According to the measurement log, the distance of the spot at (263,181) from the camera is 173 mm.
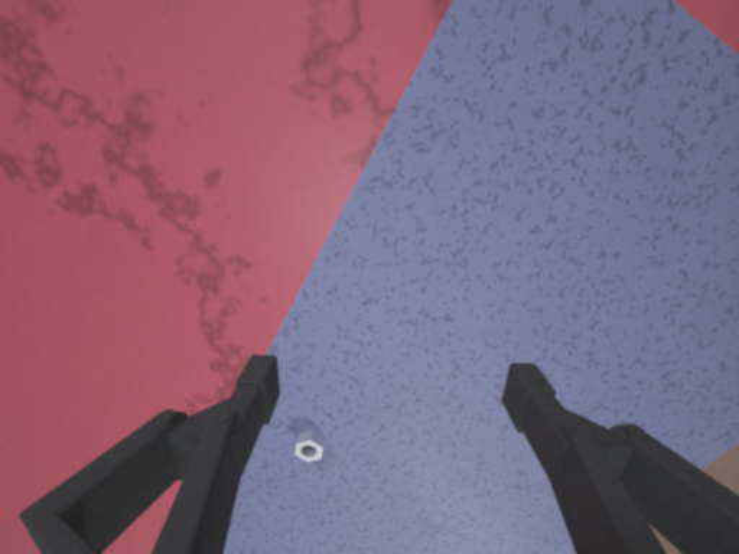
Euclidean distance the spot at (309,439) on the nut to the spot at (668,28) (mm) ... 303
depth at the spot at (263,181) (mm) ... 173
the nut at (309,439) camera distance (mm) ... 232
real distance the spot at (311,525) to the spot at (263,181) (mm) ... 295
